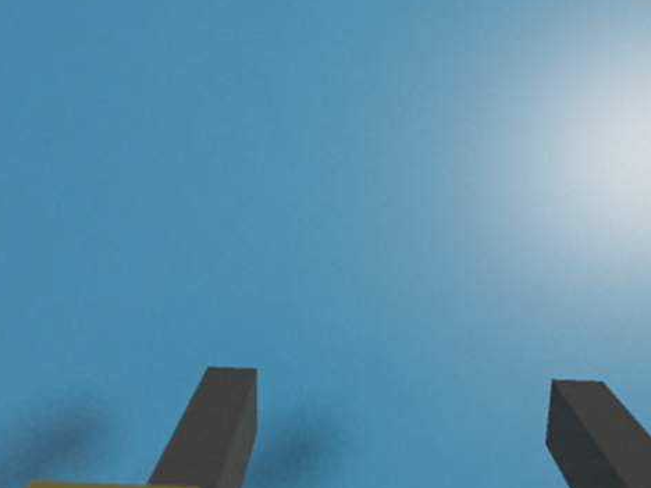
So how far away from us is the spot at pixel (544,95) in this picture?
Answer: ~18.6 centimetres
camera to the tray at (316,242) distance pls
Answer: ~17.9 centimetres
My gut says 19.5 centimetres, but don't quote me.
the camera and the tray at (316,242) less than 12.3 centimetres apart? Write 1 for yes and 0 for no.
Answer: 0
